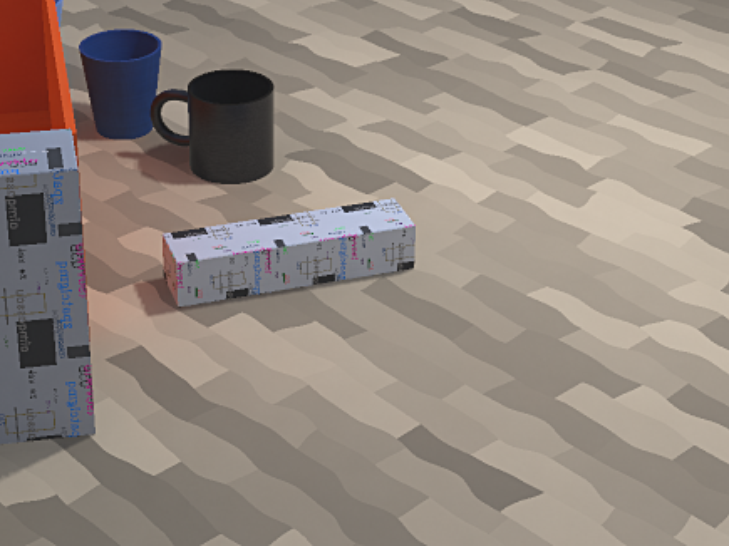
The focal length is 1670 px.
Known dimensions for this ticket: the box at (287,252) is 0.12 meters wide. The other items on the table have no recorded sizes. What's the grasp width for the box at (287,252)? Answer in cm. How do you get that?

True span: about 12.0 cm (your figure)
No estimate is needed, so the answer is 12.0 cm.
